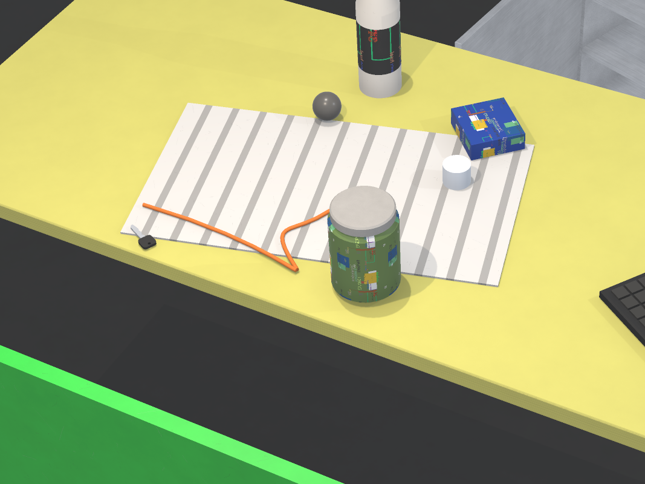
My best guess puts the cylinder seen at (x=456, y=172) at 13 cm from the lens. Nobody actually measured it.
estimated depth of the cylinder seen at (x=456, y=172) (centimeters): 205
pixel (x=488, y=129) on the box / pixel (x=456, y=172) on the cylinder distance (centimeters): 10
